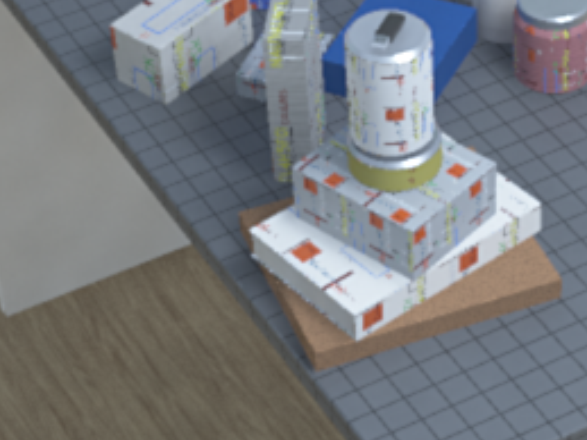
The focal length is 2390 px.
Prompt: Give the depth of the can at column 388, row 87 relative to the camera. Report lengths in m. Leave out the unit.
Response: 2.04

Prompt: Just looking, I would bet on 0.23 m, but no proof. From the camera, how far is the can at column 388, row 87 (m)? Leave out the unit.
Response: 2.04

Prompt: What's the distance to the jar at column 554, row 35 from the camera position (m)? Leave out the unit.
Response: 2.34

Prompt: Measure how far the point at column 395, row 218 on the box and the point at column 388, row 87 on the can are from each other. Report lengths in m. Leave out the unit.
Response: 0.12

